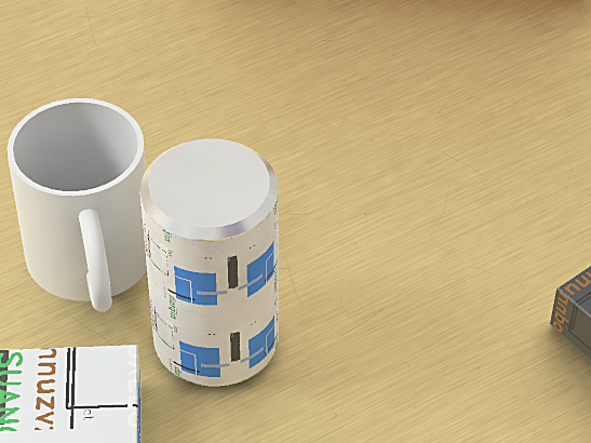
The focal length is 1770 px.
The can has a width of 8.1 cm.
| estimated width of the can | 8.1 cm |
